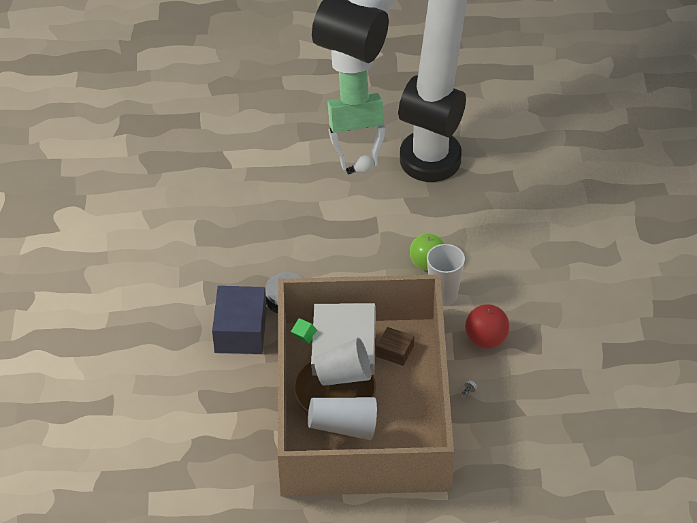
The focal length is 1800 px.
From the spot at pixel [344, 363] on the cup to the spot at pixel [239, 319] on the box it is 0.27 meters.
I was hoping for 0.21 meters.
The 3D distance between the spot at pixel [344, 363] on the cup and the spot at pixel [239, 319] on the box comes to 0.27 meters.
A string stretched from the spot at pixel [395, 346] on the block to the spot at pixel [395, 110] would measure 0.66 meters.
